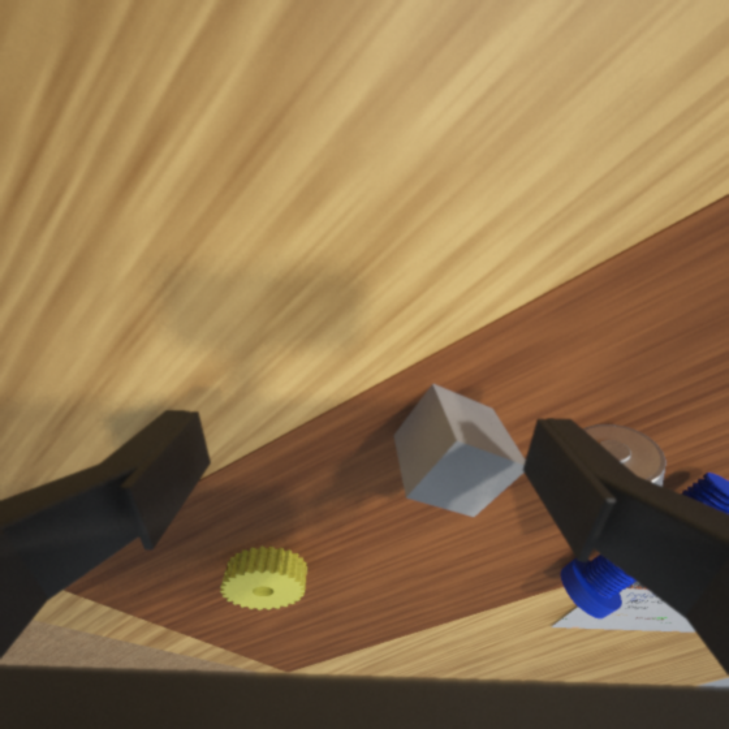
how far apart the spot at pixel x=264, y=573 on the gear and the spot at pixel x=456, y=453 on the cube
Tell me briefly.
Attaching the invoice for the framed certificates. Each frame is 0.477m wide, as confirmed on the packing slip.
Somewhere around 0.143m.
